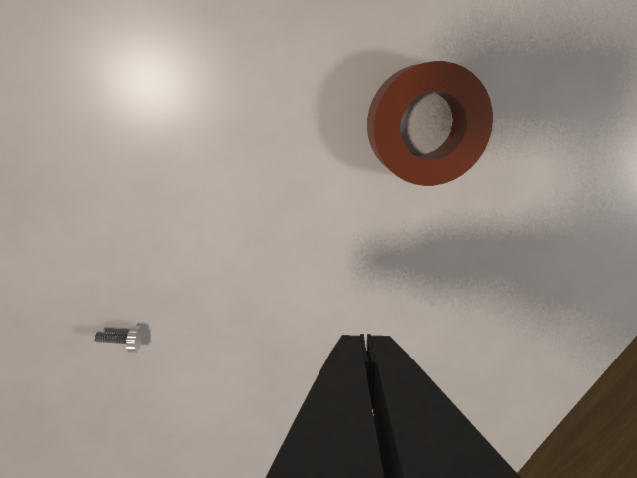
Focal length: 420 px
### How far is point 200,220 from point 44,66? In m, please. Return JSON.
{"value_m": 0.1}

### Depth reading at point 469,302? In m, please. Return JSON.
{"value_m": 0.25}

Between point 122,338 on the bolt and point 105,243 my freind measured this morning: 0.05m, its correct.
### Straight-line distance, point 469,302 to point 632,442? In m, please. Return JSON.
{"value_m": 0.34}

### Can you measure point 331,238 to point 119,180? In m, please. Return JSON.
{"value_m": 0.11}

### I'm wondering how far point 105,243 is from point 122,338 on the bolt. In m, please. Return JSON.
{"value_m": 0.05}

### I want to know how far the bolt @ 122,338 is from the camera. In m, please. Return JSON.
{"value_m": 0.22}

